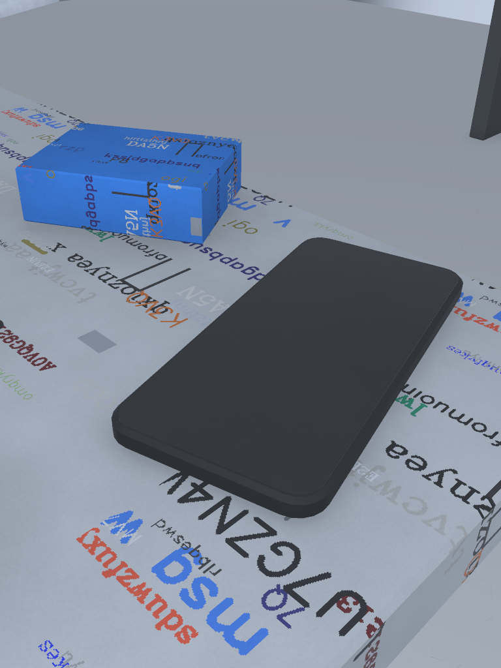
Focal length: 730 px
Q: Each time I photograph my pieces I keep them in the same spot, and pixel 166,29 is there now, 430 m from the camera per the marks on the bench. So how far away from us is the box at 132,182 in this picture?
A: 32 cm
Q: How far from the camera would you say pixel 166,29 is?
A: Roughly 428.2 cm. The 430 m figure must have the wrong number or unit.
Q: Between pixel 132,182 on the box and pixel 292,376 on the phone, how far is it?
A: 13.4 cm
